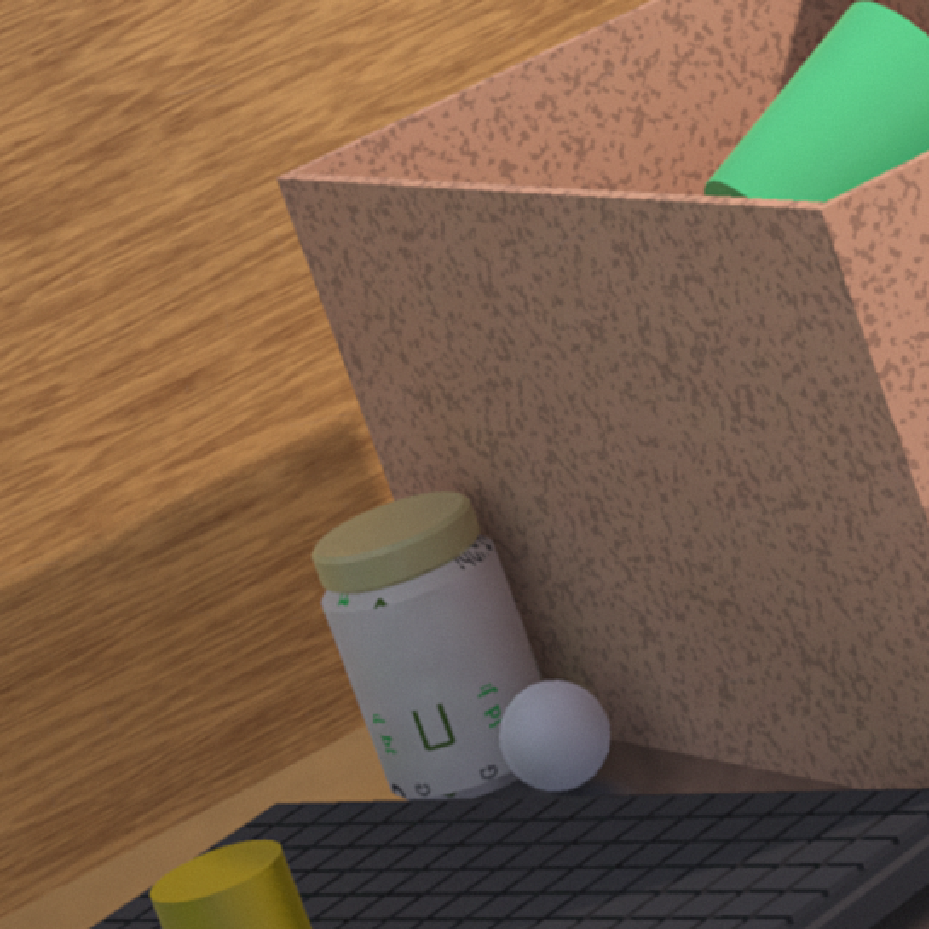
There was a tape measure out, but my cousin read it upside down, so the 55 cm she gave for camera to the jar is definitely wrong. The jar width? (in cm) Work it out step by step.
Depth ≈ 237.2 cm
Edges: (349, 680), (519, 618)
Span in pixels = √((519 - 349)² + (680 - 618)²) = 181 px
Focal length ≈ 6510 px
Real span = depth · span in pixels / focal length = 237.2 · 181 / 6510 = 6.6 cm
